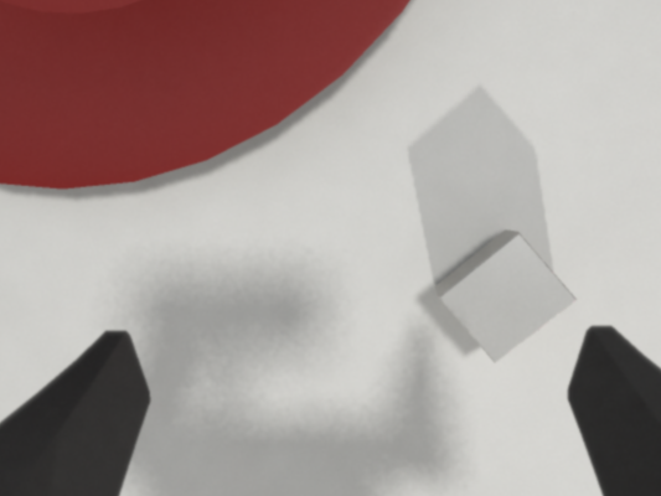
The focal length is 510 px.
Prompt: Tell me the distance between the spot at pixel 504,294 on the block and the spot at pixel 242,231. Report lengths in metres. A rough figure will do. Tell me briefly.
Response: Just about 0.08m.

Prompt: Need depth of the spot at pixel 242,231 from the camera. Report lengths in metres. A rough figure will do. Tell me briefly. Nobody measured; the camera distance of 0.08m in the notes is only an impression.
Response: About 0.17m.

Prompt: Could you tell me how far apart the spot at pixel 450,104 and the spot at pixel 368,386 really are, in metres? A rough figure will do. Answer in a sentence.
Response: That's roughly 0.09m.

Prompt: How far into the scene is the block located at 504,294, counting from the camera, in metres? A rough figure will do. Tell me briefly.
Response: About 0.13m.

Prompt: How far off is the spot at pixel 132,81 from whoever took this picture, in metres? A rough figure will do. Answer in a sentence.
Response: It's about 0.16m away.

